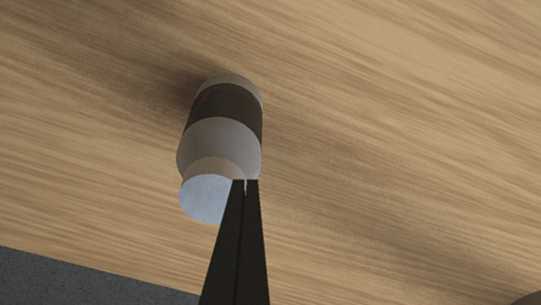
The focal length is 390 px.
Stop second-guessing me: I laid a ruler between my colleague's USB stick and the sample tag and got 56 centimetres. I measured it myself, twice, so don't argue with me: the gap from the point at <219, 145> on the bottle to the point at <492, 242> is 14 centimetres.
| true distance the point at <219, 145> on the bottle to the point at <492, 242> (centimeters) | 14 |
